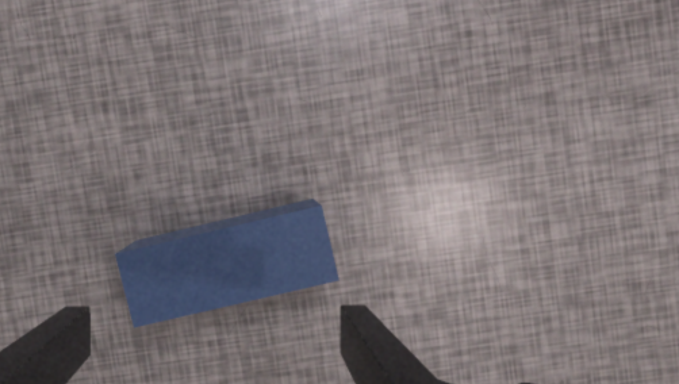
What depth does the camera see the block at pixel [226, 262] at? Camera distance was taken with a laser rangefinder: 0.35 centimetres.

Roughly 17.6 centimetres. The 0.35 centimetres figure must have the wrong number or unit.

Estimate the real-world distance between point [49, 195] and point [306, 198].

12.2 centimetres

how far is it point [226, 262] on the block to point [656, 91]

21.1 centimetres

